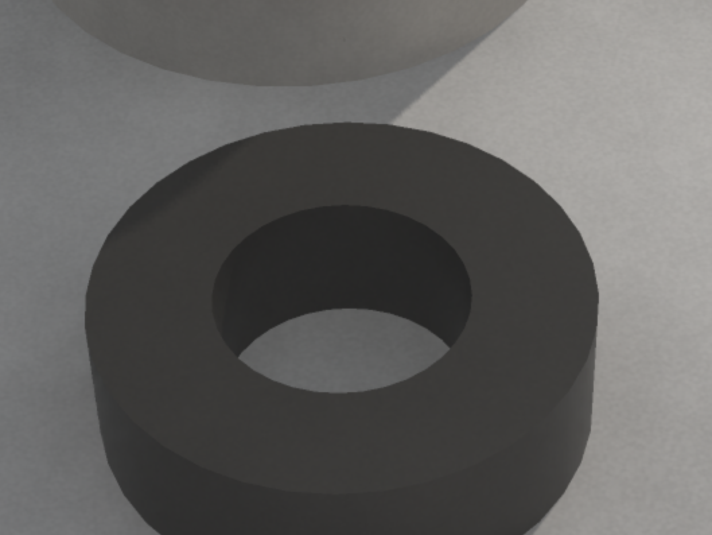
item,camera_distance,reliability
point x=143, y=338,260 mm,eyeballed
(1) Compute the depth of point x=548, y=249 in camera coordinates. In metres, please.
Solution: 0.325
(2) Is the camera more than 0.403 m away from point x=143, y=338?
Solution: no
